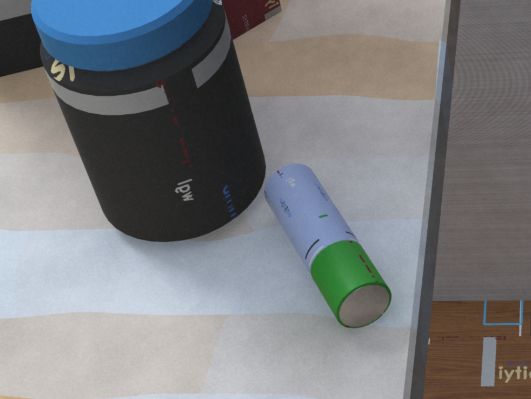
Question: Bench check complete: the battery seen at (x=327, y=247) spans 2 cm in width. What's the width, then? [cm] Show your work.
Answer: True span ≈ 2.0 cm, as given
So the width is 2.0 cm.
